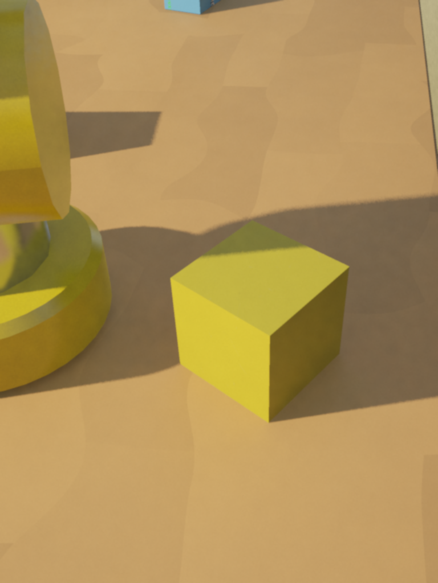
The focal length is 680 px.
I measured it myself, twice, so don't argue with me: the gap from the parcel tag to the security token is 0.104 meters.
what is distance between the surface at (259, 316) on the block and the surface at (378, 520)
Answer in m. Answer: Taking depth into account, the surface at (259, 316) on the block and the surface at (378, 520) are 0.078 meters apart.
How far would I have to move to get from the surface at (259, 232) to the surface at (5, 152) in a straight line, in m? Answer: A string stretched from the surface at (259, 232) to the surface at (5, 152) would measure 0.102 meters.
